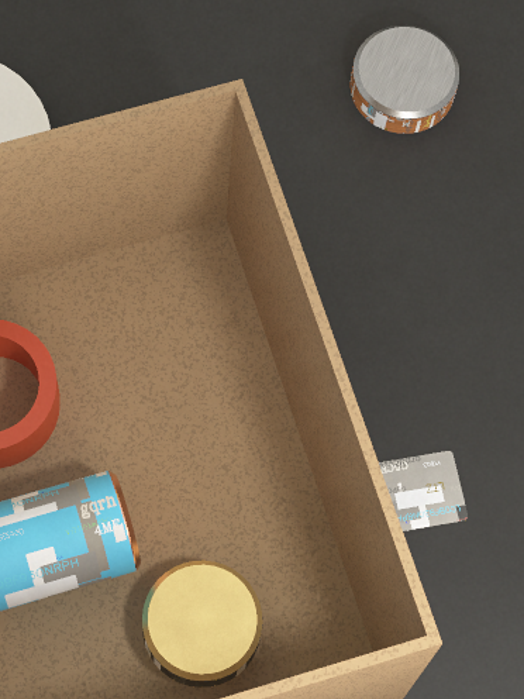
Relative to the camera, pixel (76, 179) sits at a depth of 1296 mm.
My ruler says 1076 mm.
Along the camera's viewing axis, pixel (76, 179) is 1076 mm out.
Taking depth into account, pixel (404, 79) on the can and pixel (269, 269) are 201 mm apart.
